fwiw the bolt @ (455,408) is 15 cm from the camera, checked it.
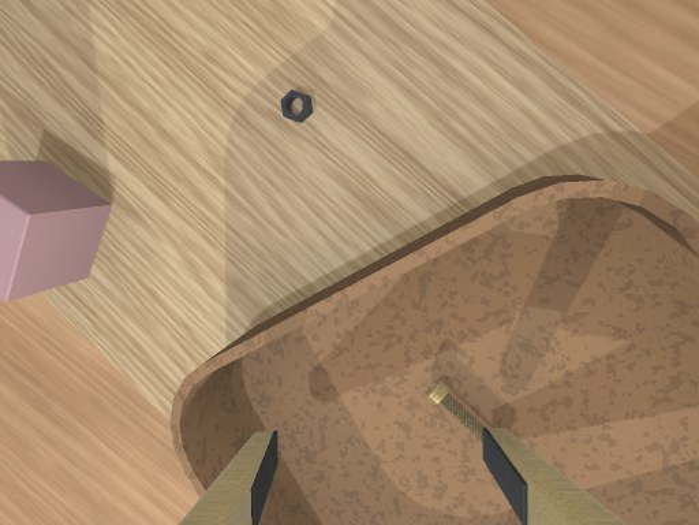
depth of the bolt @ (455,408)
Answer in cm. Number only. 15
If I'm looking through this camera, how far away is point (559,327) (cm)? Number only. 14
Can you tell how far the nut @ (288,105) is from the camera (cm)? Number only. 15.1
